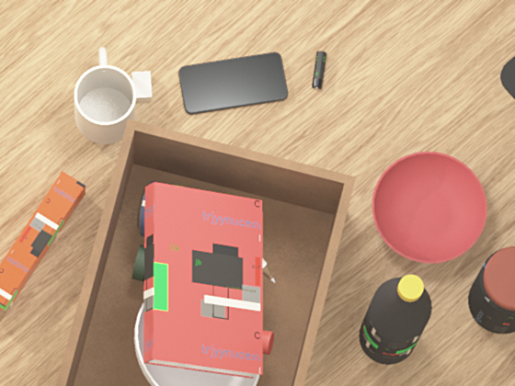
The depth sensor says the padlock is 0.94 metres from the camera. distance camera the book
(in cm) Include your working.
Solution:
Real size ≈ 23.4 cm
Edge pixels: (202, 190), (202, 370)
Apparent size = 370 - 190 = 180 px
Focal length ≈ 2960 px
Distance from the camera = focal length * real size / apparent size = 2960 * 23.4 / 180 = 384.8 cm
